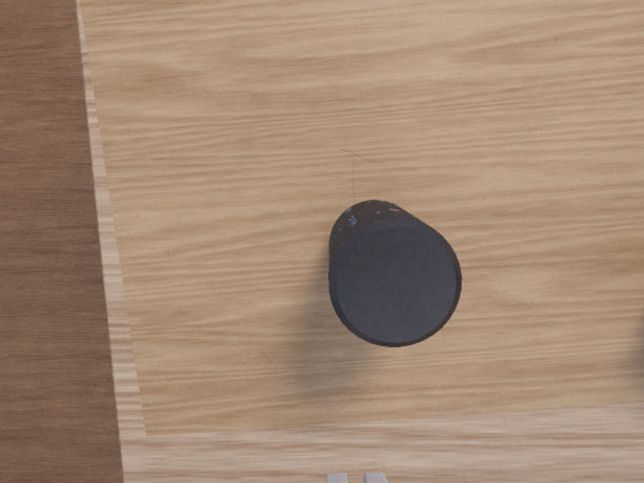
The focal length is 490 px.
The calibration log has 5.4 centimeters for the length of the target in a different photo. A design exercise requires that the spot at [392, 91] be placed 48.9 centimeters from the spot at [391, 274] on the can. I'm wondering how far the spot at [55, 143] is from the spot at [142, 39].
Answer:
111.2 centimeters
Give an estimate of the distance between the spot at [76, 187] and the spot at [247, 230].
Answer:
112.4 centimeters
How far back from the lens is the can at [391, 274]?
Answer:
23.7 centimeters
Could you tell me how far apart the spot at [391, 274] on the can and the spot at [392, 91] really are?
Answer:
16 centimeters
